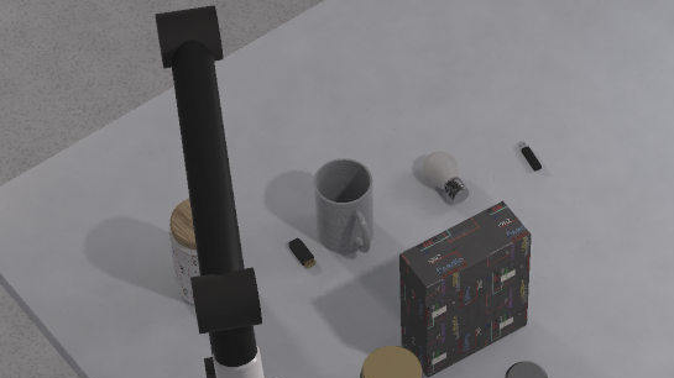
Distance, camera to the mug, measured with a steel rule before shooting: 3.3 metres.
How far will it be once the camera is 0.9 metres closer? 2.4 metres
